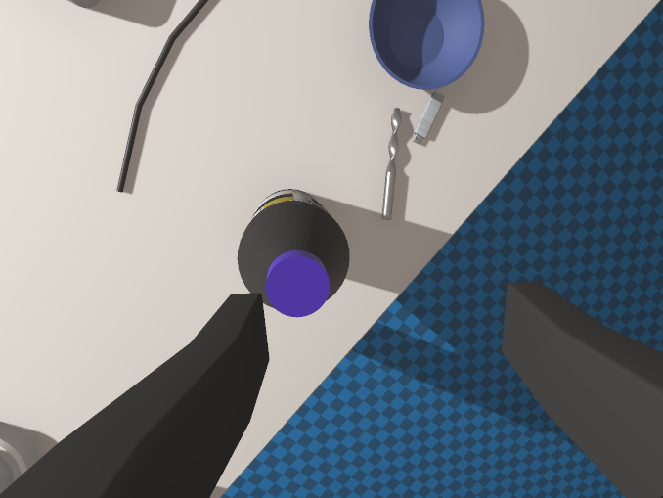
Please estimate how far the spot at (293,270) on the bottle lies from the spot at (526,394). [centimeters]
145.8
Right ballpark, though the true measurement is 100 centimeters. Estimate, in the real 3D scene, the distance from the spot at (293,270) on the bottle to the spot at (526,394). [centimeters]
100
